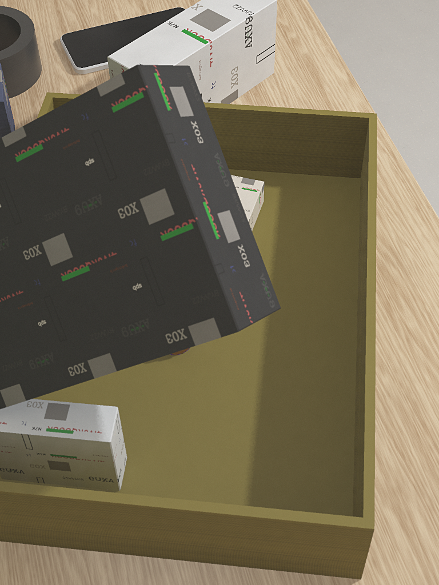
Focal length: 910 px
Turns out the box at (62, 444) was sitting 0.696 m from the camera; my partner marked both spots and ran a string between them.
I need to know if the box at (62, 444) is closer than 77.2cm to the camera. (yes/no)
yes

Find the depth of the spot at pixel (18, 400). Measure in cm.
67.8cm

